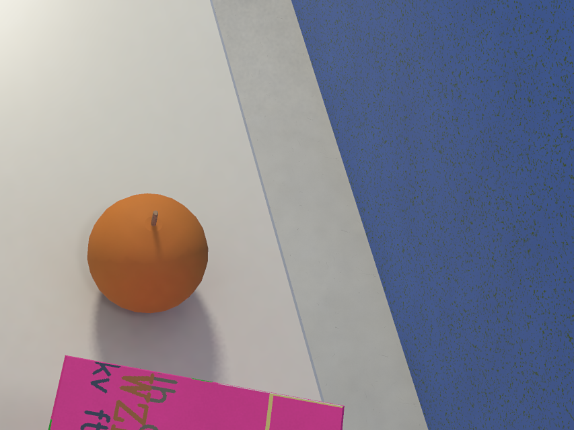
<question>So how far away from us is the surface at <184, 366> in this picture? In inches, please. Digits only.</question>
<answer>25</answer>
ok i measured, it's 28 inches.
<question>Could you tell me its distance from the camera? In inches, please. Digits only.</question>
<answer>28</answer>
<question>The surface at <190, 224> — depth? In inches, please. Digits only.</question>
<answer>27</answer>
